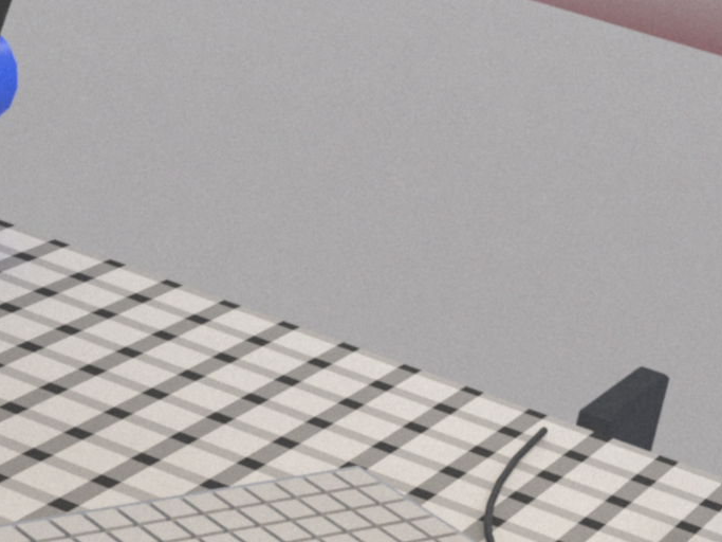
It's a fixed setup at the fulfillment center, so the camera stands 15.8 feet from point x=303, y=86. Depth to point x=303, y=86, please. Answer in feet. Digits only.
15.8

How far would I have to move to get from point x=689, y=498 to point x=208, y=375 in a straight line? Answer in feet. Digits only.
0.9

